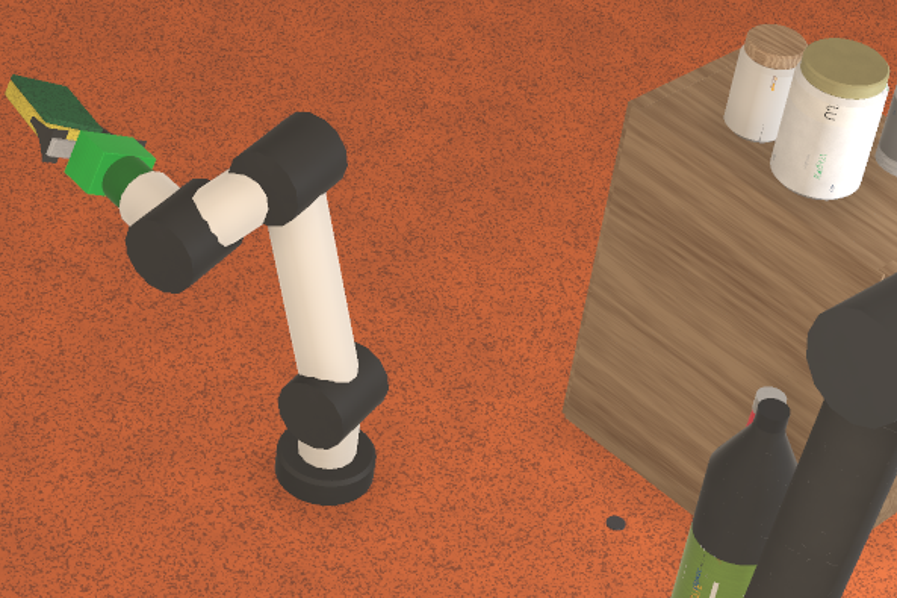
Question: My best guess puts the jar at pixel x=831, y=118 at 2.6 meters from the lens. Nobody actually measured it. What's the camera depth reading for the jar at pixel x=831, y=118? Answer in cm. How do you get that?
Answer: Actual size ~ 8.5 cm
Edges: (785, 105), (875, 132)
Size in pixels = sqrt((875 - 785)**2 + (132 - 105)**2) = 94 px
Focal length ~ 2310 px
Distance = focal length * actual size / size in pixels = 2310 * 8.5 / 94 = 208.9 cm
